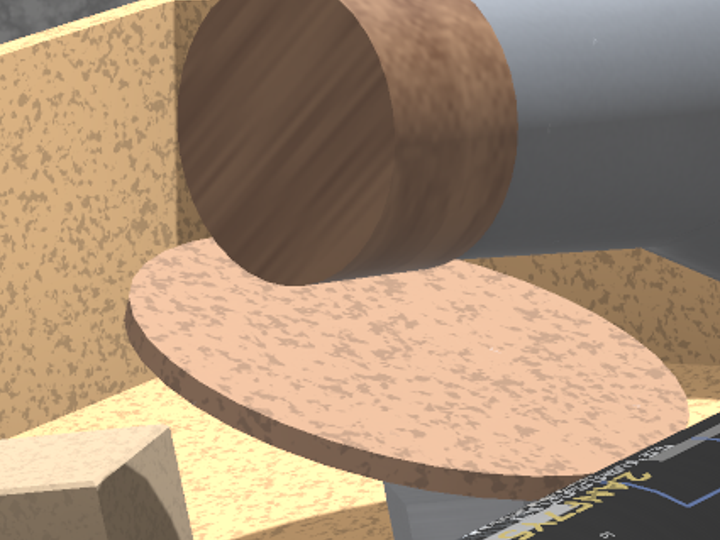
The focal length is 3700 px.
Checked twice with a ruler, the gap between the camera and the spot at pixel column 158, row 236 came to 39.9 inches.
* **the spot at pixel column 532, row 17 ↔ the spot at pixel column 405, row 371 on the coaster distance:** 11 inches.
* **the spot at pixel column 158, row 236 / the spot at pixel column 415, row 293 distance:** 8.4 inches.
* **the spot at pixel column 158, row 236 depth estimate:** 39.9 inches.
